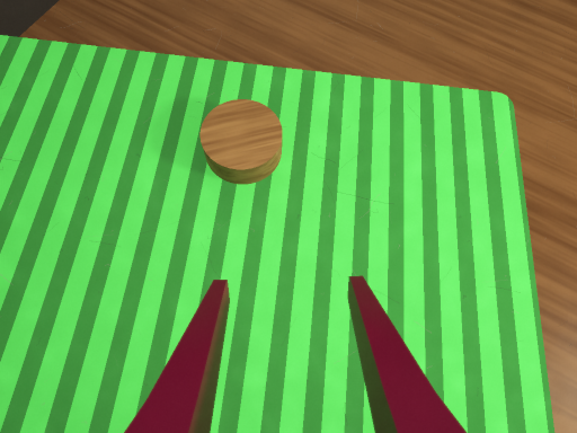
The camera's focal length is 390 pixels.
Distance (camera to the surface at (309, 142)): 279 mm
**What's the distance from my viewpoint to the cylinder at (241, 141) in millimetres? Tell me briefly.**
The cylinder at (241, 141) is at a depth of 252 mm.

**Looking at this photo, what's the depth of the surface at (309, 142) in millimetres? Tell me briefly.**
The distance from the camera to the surface at (309, 142) is 279 mm.

